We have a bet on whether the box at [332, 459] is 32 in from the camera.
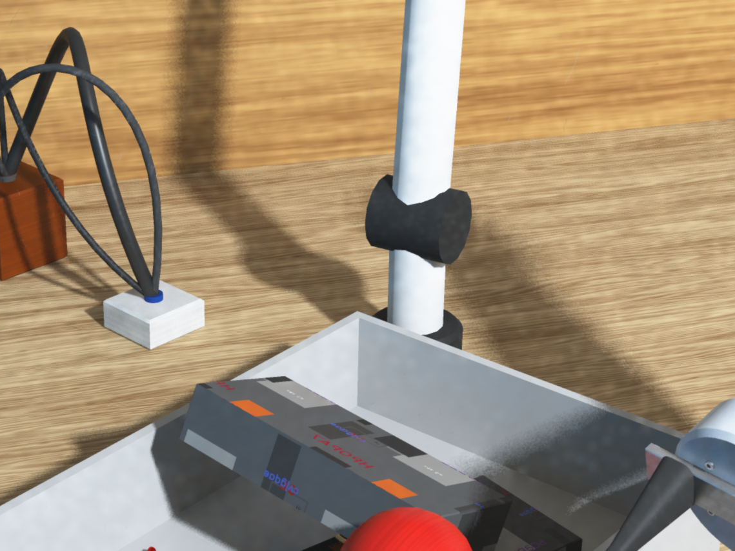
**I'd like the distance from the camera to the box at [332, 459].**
approx. 42 in

